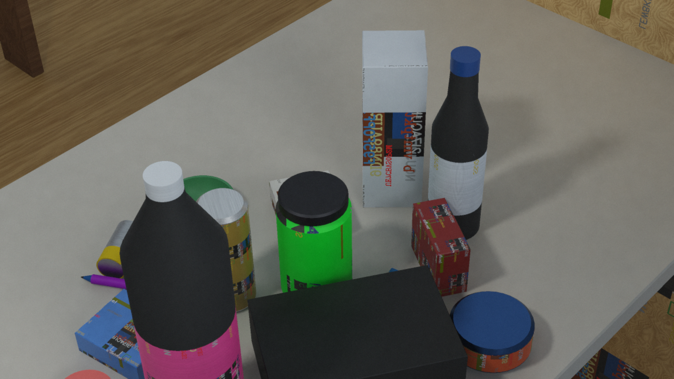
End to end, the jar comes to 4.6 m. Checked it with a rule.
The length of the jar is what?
It looks closer to 4.6 inches, so I'd double-check that 4.6 m.
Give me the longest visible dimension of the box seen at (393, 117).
8.2 inches
